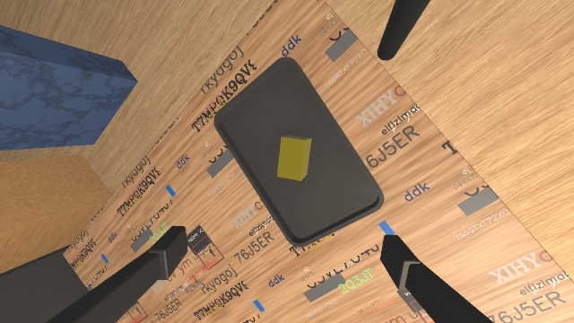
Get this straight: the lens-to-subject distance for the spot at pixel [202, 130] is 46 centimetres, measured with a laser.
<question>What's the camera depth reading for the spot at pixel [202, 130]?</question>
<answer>46 centimetres.</answer>
